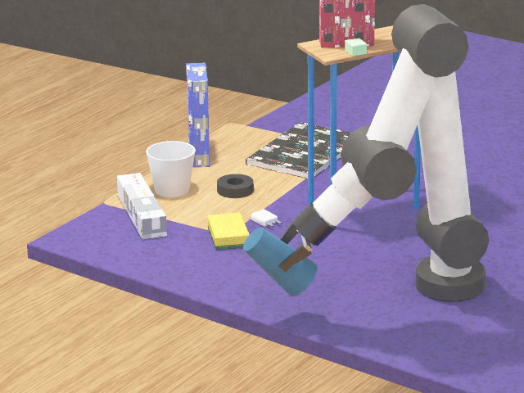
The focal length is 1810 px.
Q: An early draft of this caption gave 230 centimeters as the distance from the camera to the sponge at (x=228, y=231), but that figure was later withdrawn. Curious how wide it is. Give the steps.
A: Distance: about 314.2 cm
Opposite edges: (210, 232), (247, 229)
Span in pixels = sqrt((247 - 210)^2 + (232 - 229)^2) = 37 px
Real span = distance * span in pixels / focal length = 314.2 * 37 / 1810 = 6.4 cm
